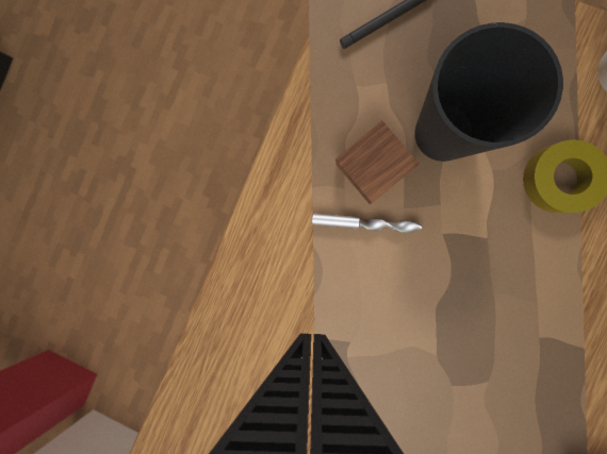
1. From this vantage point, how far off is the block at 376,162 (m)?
0.29
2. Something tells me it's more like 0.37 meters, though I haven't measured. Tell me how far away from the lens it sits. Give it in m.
0.29
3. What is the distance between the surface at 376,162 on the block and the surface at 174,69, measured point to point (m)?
1.32
